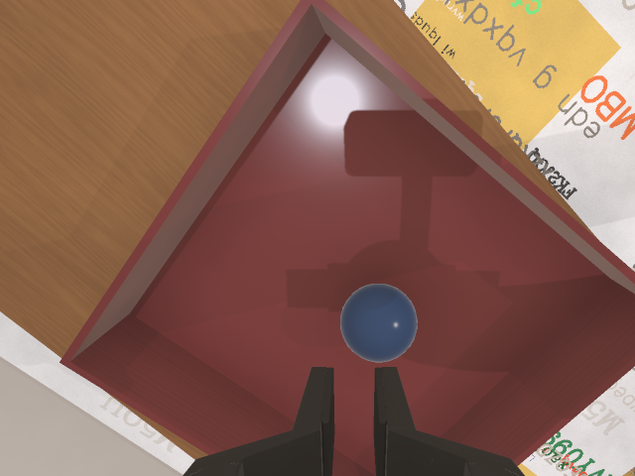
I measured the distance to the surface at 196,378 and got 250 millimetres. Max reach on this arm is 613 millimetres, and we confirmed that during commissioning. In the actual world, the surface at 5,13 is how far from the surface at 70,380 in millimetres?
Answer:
Approximately 220mm.
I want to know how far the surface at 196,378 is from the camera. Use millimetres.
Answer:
250mm.
